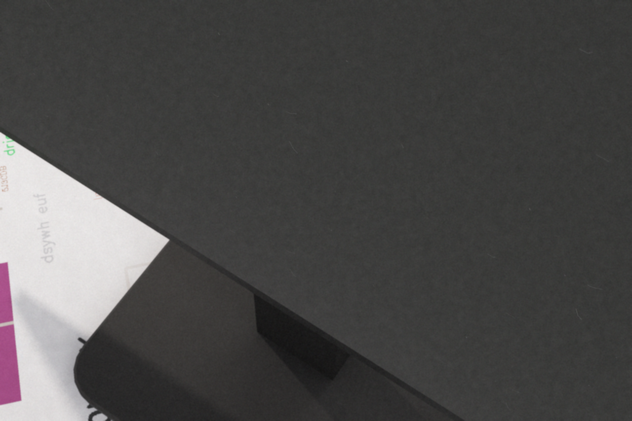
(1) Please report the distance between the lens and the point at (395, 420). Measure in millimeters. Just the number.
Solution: 558
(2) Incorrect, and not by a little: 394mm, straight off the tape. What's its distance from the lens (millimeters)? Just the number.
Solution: 394
